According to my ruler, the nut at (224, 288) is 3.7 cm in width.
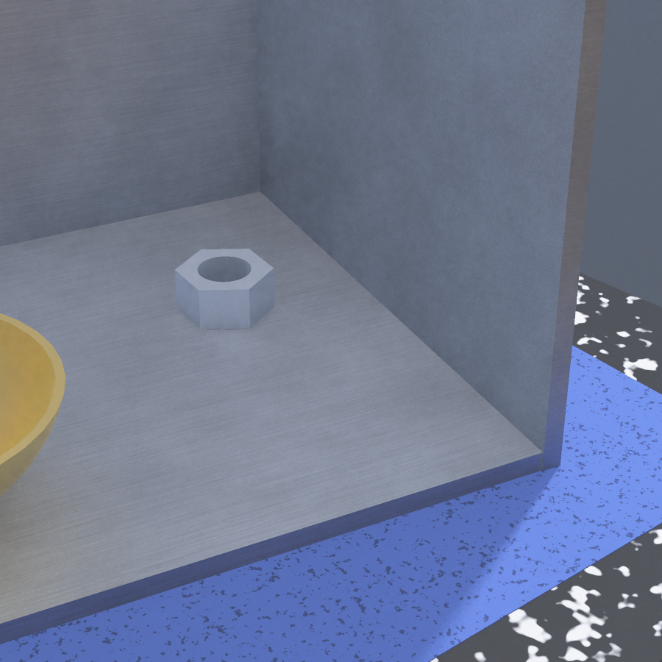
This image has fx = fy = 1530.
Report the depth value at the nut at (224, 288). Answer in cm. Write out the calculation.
Real size = 3.7 cm (given)
Edge pixels: (176, 290), (274, 288)
Size in the image = √((274 − 176)² + (290 − 288)²) = 98 px
Depth = focal length × real size / size in the image = 1530 × 3.7 / 98 = 57.8 cm
